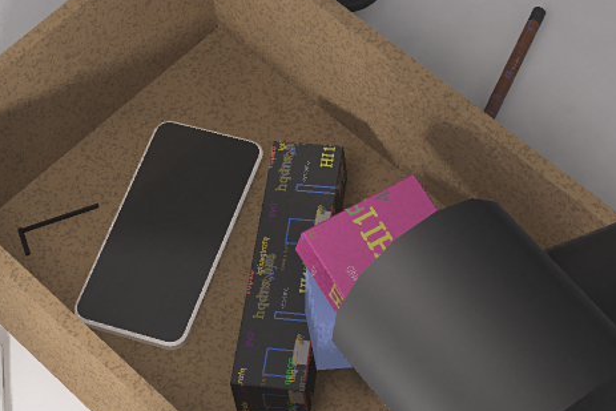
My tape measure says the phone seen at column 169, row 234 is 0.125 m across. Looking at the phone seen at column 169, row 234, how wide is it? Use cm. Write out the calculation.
Real size ~ 12.5 cm, as given
Answer: 12.5 cm
